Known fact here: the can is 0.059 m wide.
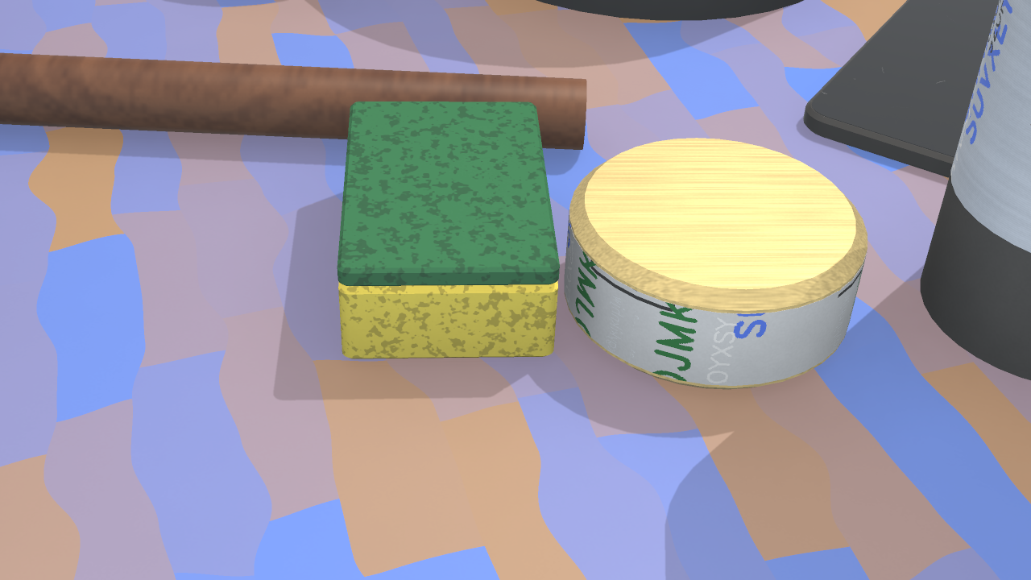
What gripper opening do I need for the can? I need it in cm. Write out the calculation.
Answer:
Actual span ≈ 5.9 cm, as given
No estimate is needed, so the answer is 5.9 cm.
